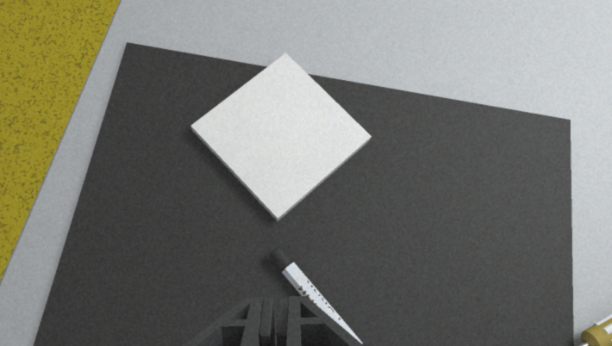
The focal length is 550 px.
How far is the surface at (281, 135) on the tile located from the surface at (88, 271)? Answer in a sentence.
It comes to 12.4 centimeters.
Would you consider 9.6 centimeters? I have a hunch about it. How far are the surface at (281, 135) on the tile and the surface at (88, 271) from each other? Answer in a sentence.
The distance is about 12.4 centimeters.
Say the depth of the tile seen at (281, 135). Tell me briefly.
Close to 31.1 centimeters.
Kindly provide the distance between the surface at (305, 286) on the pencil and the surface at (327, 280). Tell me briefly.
1.5 centimeters
